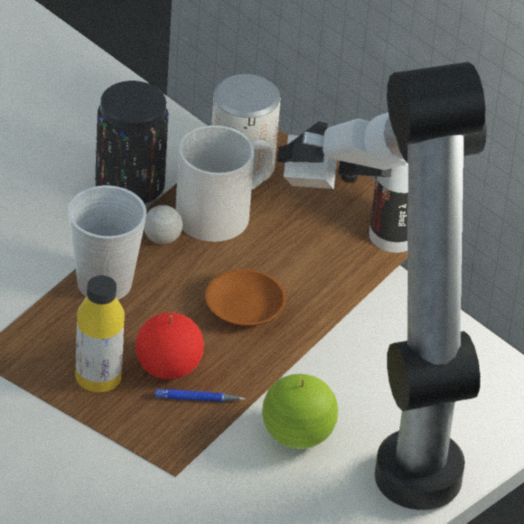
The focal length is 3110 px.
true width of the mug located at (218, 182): 8 cm
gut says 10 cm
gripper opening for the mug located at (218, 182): 8 cm
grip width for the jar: 8 cm
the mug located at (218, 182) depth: 337 cm
